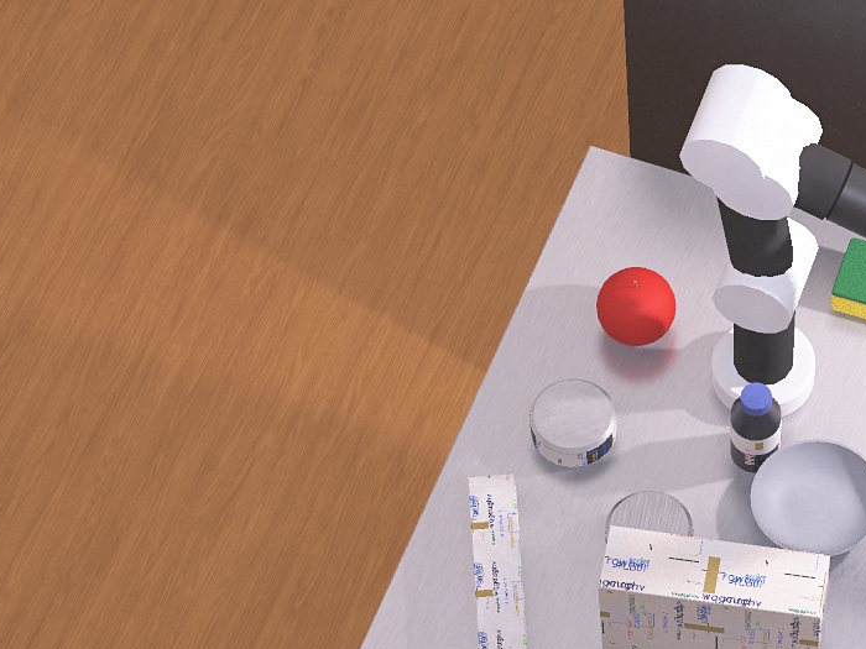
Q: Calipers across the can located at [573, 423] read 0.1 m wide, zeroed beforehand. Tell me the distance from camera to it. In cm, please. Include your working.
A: Physical span ≈ 10.0 cm (given)
Endpoints: (530, 423), (615, 423)
Span in pixels = 615 - 530 = 85 px
Focal length ≈ 3340 px
Distance = focal length * physical span / span in pixels = 3340 * 10.0 / 85 = 392.9 cm
